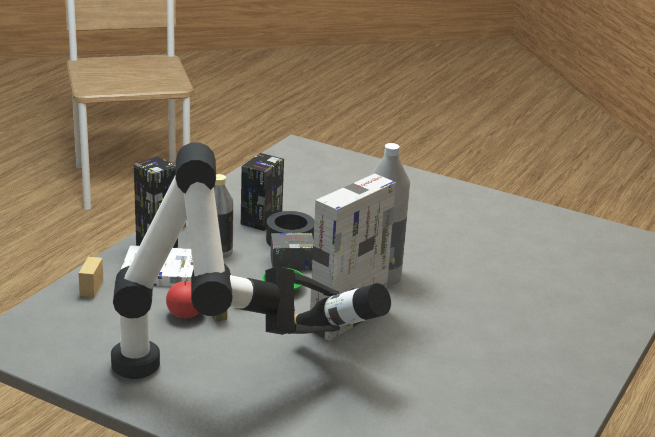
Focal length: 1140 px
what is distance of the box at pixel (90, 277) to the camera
2.34 meters
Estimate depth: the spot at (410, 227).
2.72 meters
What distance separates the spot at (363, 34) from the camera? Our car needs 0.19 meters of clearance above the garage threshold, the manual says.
6.2 meters
